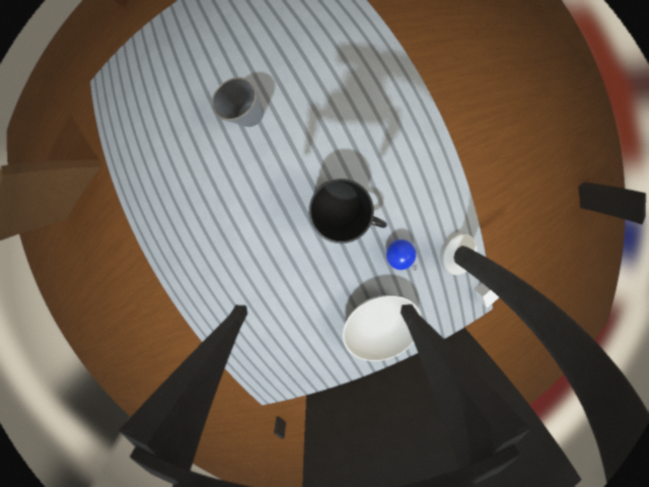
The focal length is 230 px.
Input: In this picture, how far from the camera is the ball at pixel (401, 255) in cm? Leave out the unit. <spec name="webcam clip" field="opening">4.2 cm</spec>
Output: 38.1
